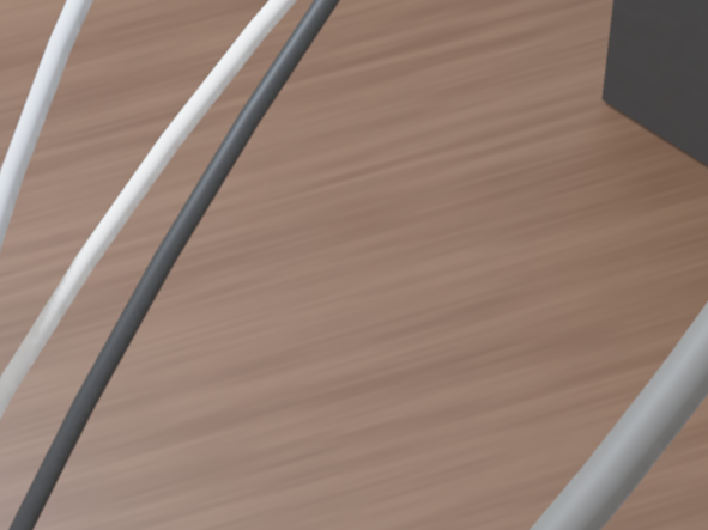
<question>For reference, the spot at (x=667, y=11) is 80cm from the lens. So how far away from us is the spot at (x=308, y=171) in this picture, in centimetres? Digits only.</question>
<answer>84.4</answer>
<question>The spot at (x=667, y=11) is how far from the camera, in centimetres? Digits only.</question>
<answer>80</answer>
